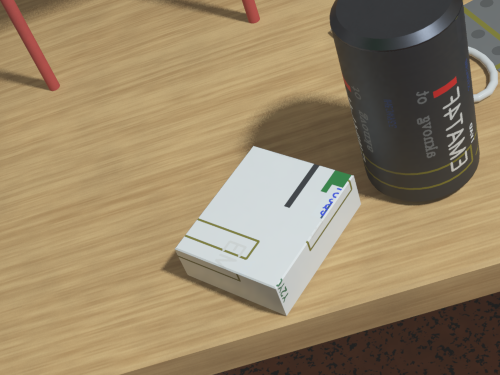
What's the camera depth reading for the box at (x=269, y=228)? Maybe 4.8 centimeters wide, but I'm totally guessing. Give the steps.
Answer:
Real size ≈ 7.4 cm
Opposite edges: (219, 190), (323, 260)
Size in pixels = √((323 − 219)² + (260 − 190)²) = 125 px
Focal length ≈ 920 px
Depth = focal length × real size / size in pixels = 920 × 7.4 / 125 = 54.5 cm
